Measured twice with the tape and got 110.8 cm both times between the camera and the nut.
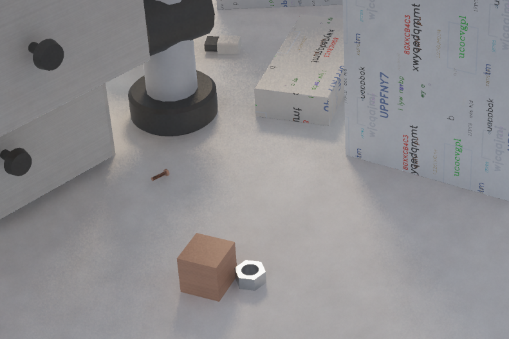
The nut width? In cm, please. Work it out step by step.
Depth ≈ 110.8 cm (your figure)
Endpoints: (235, 275), (265, 275)
Apparent size = 265 - 235 = 30 px
Focal length ≈ 1210 px
Actual size = depth × apparent size / focal length = 110.8 × 30 / 1210 = 2.7 cm
